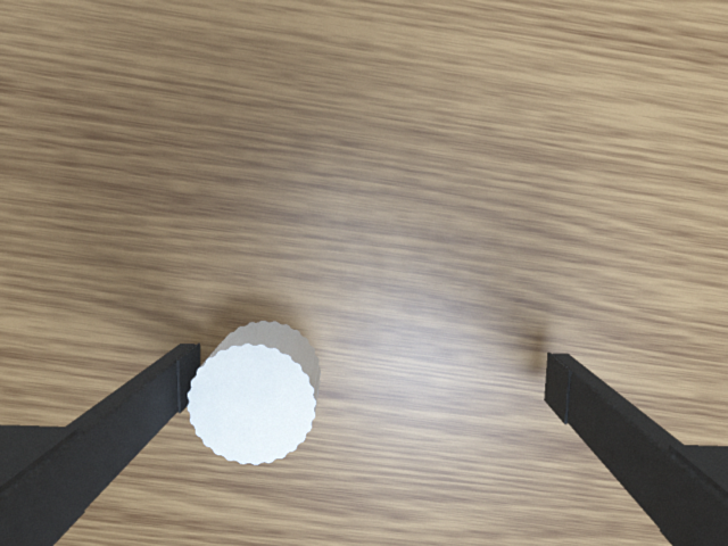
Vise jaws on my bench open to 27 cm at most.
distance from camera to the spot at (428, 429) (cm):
16
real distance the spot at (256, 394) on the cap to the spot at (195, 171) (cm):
7
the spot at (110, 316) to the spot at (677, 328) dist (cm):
18
